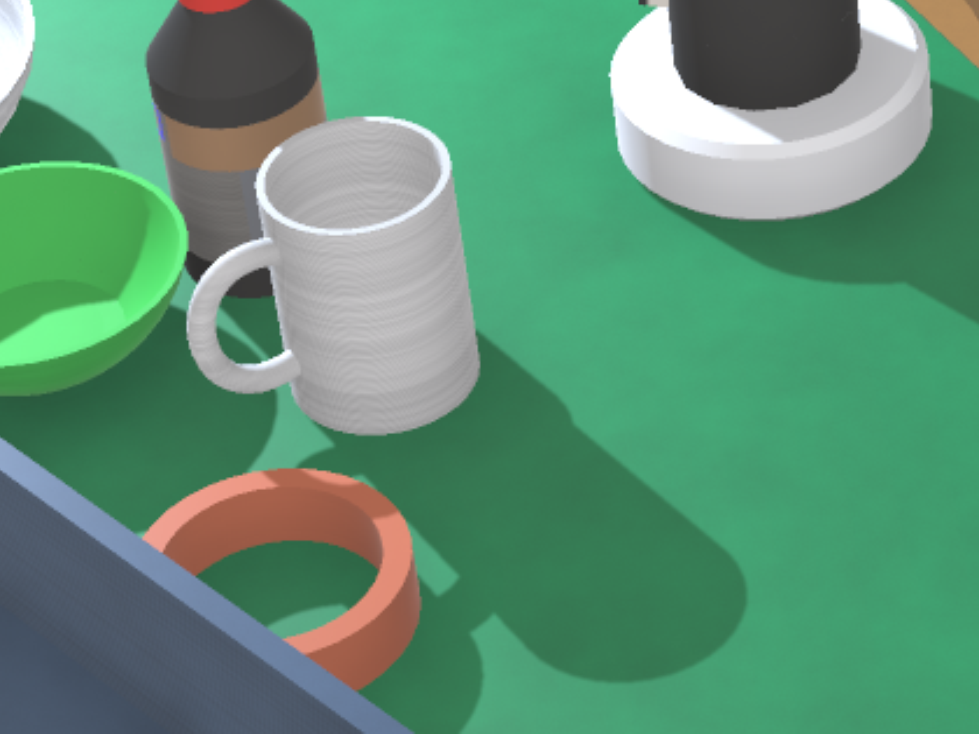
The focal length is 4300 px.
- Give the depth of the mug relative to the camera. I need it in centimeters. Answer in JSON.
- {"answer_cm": 148}
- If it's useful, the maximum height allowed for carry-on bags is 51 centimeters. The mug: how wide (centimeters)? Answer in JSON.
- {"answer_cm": 10}
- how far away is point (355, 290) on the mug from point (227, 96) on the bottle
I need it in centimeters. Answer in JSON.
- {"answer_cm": 10}
